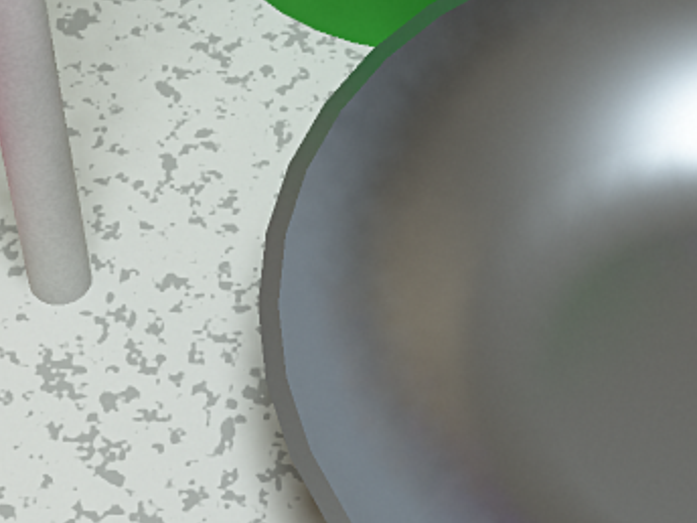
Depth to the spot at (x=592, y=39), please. 0.377 meters
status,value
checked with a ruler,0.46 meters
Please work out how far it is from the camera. 0.46 meters
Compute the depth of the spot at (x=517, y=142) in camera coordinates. 0.455 meters
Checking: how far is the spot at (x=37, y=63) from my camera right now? 0.394 meters
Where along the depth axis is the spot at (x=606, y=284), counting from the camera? 0.446 meters
